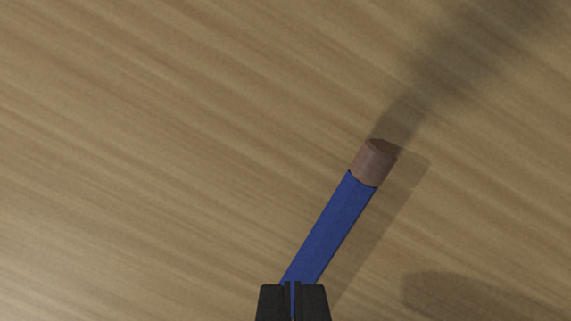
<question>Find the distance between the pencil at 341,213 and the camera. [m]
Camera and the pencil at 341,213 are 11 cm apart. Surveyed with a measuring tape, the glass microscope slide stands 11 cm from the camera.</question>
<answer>0.11 m</answer>
